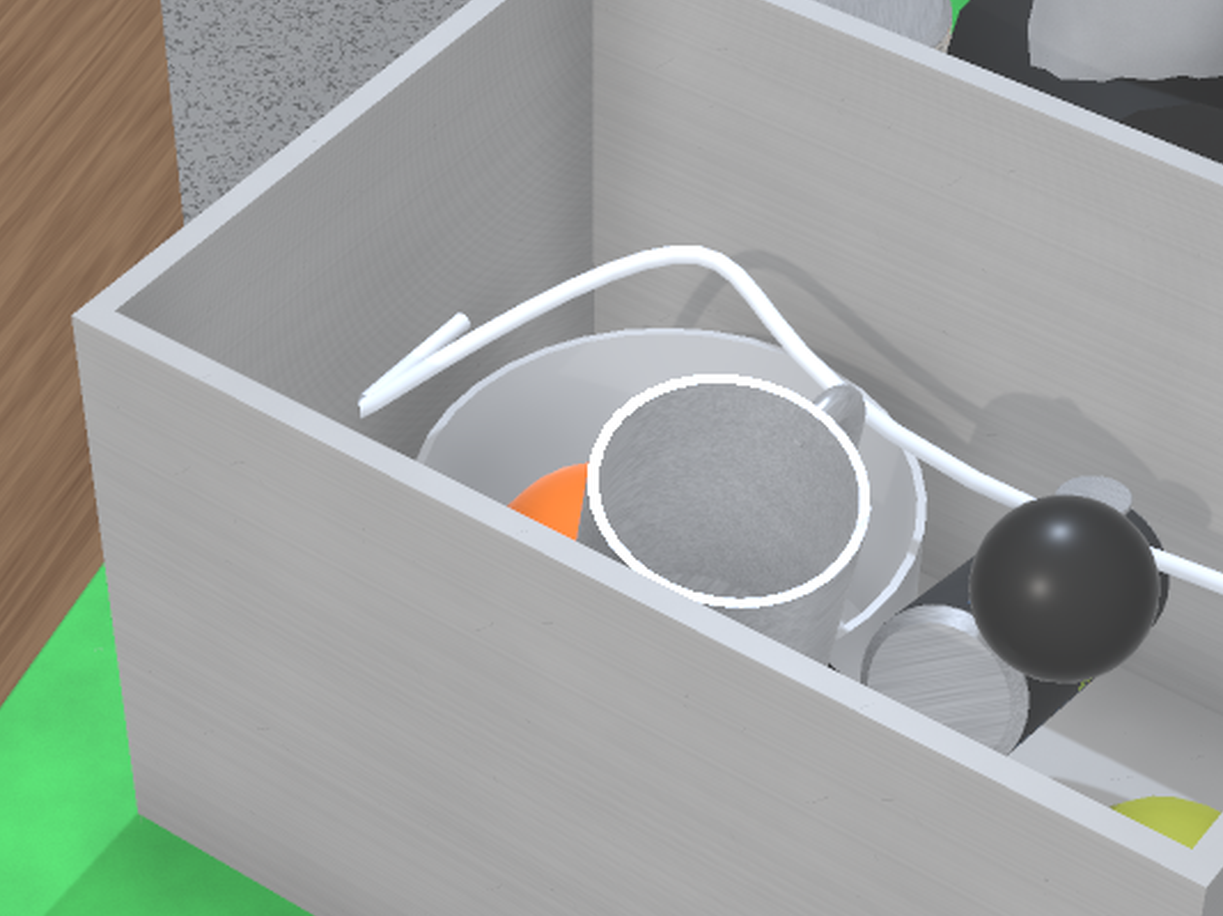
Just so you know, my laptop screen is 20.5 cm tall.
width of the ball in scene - 5.3 cm
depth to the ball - 101.8 cm
